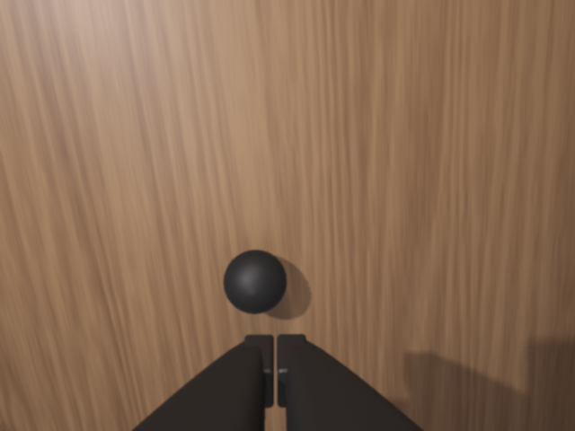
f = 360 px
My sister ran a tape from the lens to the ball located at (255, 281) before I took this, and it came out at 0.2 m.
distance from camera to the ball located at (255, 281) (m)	0.2
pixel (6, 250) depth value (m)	0.229
